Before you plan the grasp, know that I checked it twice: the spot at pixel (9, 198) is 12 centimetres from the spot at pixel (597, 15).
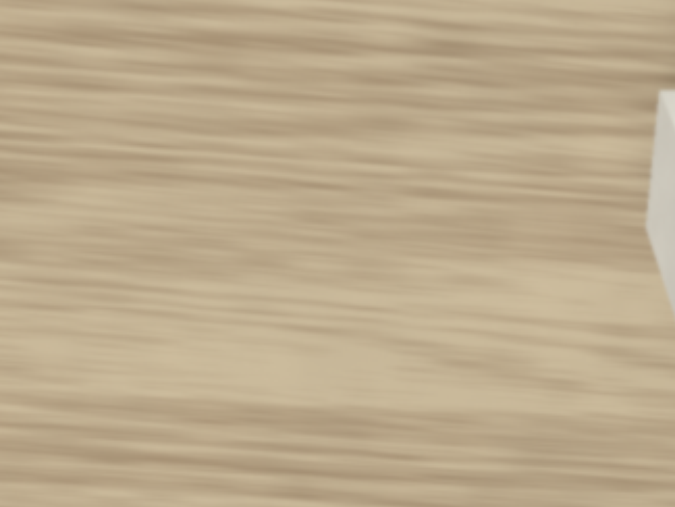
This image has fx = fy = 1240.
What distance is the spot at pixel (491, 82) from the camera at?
23.7 centimetres
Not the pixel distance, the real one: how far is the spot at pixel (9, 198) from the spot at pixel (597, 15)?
12 centimetres
